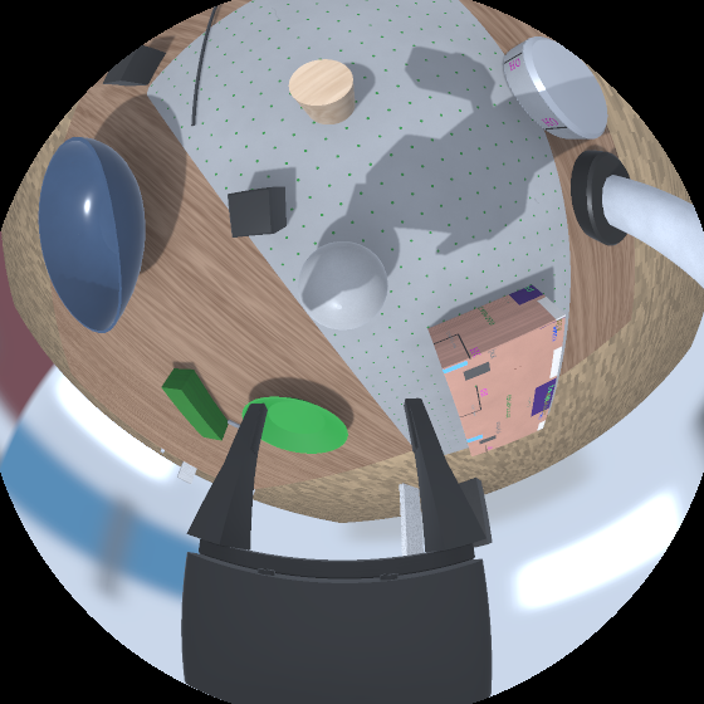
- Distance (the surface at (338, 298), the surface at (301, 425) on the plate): 235 millimeters
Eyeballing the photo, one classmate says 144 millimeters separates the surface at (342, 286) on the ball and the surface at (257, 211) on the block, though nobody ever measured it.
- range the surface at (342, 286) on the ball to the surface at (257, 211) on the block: 70 millimeters
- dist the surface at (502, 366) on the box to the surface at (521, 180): 145 millimeters
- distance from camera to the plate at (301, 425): 304 millimeters
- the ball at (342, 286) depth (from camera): 116 millimeters
